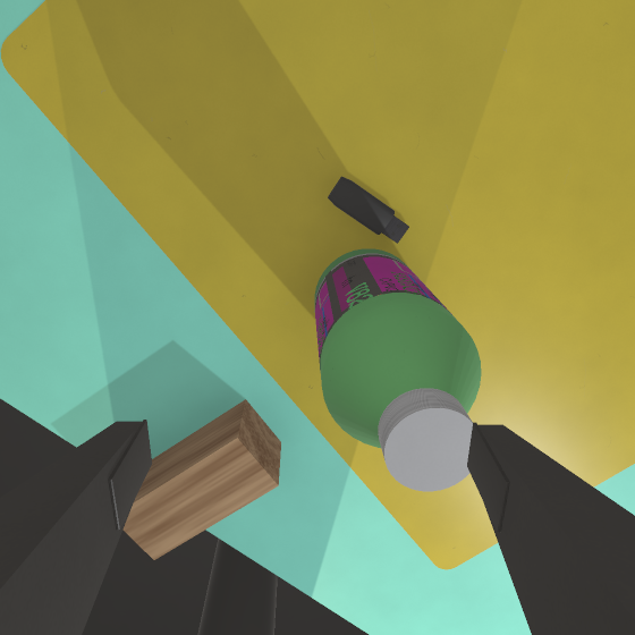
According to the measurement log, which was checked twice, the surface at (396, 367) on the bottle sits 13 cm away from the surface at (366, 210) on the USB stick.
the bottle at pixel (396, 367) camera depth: 17 cm.
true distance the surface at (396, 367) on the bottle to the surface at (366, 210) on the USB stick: 13 cm.
